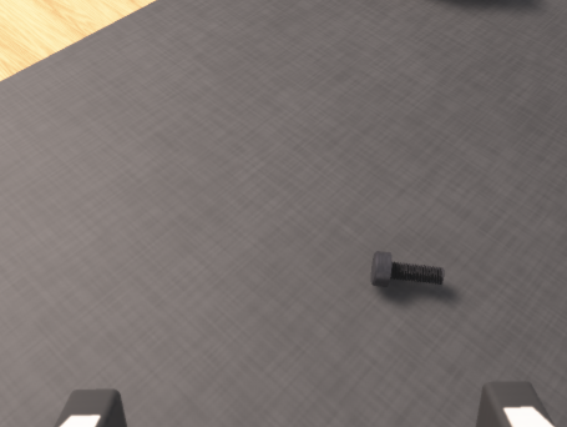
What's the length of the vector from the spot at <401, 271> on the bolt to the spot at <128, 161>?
5.7 inches
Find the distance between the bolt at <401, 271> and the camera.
9.1 inches
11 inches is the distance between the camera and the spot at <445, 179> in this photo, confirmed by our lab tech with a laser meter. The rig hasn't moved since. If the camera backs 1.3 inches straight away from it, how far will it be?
12.3 inches
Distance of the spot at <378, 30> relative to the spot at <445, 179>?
4.9 inches
